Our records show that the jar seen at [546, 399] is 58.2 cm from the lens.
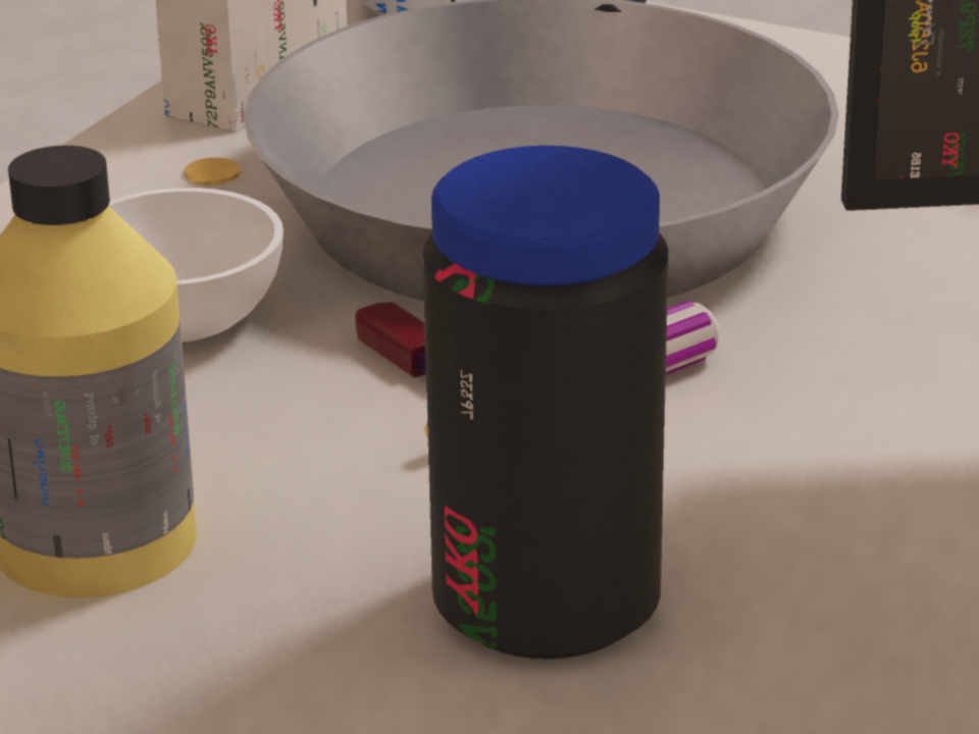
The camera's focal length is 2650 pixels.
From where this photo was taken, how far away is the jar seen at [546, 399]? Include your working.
Depth ≈ 58.2 cm (from the question)
So the depth is 58.2 cm.
